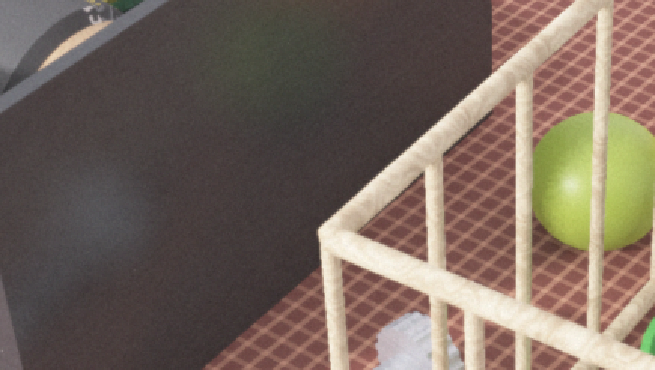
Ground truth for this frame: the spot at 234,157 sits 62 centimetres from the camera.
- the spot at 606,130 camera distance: 56.9 centimetres
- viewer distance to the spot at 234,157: 62 centimetres
